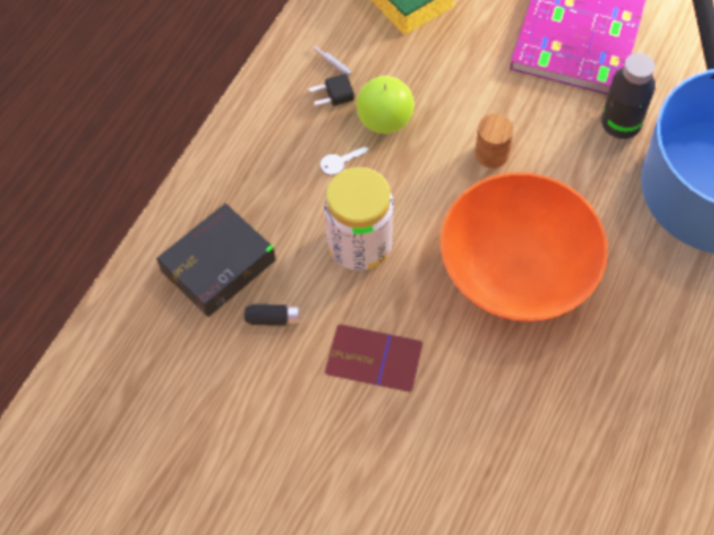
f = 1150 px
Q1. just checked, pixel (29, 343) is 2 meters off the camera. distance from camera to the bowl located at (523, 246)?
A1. 1.175 meters.

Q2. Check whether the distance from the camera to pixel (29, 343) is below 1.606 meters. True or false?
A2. False.

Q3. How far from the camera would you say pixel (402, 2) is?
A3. 1.278 meters.

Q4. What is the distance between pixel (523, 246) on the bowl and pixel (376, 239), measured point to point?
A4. 0.163 meters.

